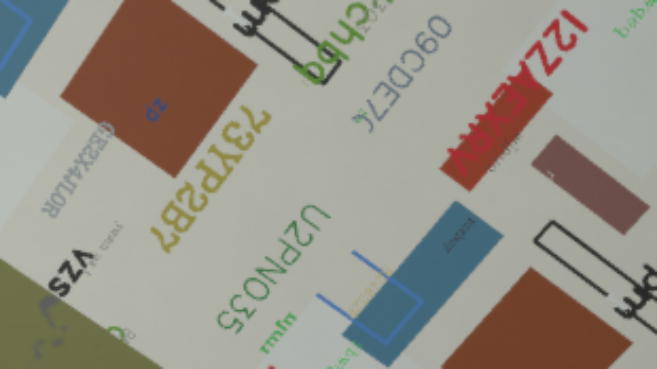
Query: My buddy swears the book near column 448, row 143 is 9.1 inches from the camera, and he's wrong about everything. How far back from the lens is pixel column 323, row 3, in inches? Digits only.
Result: 7.6
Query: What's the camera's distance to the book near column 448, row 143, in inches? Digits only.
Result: 7.9
